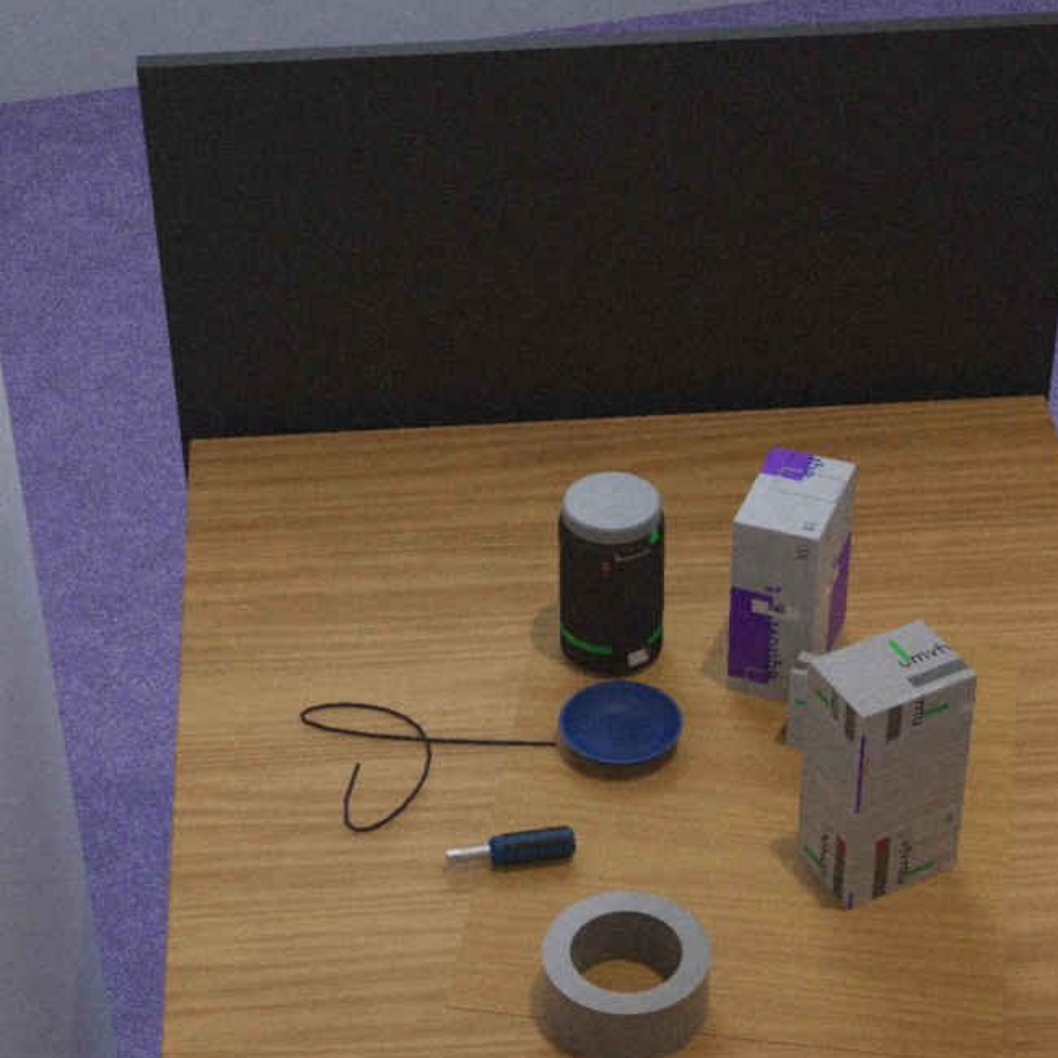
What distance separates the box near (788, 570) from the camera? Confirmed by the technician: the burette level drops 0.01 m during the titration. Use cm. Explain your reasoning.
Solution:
Real span ≈ 18.9 cm
Edges: (780, 700), (797, 453)
Span in pixels = √((797 - 780)² + (700 - 453)²) = 248 px
Focal length ≈ 2800 px
Depth = focal length × real span / span in pixels = 2800 × 18.9 / 248 = 213.4 cm
